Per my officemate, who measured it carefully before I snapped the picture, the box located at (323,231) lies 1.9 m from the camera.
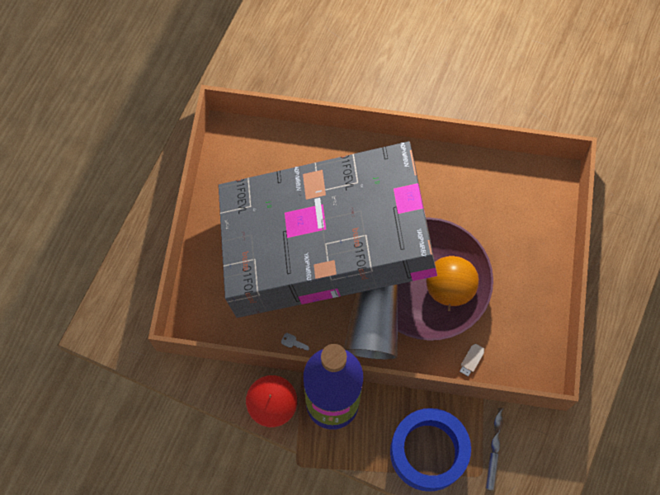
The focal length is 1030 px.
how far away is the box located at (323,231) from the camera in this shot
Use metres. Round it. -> From what you told me, 1.9 m.
